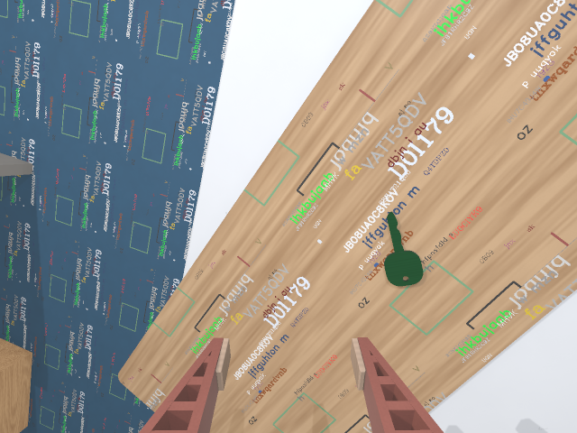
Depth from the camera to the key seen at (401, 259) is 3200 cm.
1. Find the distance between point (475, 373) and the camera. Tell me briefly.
About 23.8 cm.
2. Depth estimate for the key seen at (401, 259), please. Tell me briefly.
That 3200 cm doesn't fit this picture. I'd estimate 22.9 cm.
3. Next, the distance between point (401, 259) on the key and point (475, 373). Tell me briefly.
Around 10.1 cm, point to point.
